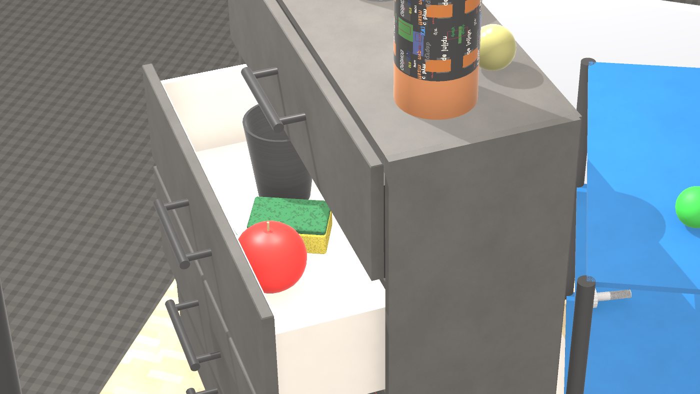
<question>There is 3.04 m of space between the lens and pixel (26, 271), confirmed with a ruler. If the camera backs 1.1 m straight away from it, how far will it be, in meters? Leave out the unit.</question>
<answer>4.14</answer>
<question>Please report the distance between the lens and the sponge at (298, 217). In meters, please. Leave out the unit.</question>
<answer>1.61</answer>
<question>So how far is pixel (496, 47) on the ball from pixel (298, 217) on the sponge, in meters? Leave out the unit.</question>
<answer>0.36</answer>
